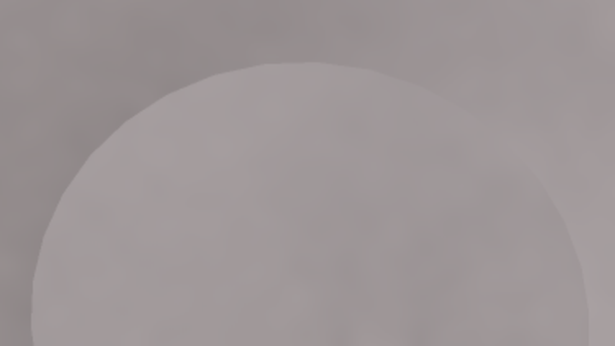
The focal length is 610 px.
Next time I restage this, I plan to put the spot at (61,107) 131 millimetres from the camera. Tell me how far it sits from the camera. 106 millimetres.
